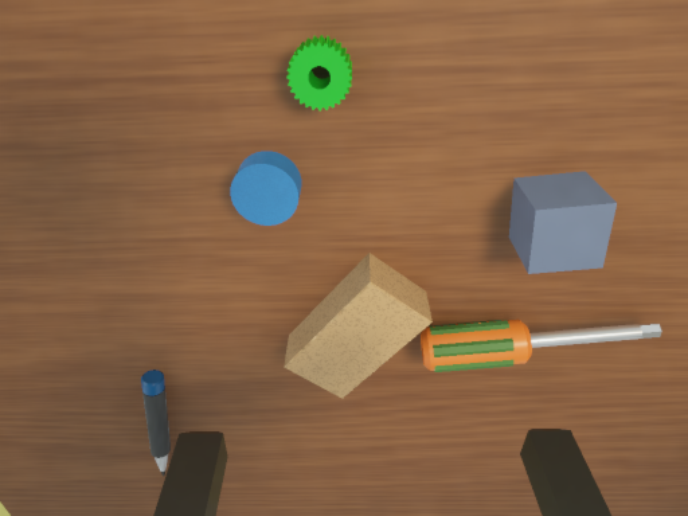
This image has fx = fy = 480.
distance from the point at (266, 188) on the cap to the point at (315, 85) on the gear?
Approx. 4.8 centimeters
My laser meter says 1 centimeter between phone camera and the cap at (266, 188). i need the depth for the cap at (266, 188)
About 20.8 centimeters, going by the photo. Is 1 centimeter a typo?
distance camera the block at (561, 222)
Approx. 19.5 centimeters
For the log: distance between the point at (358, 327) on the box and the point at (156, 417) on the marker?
Approx. 15.3 centimeters
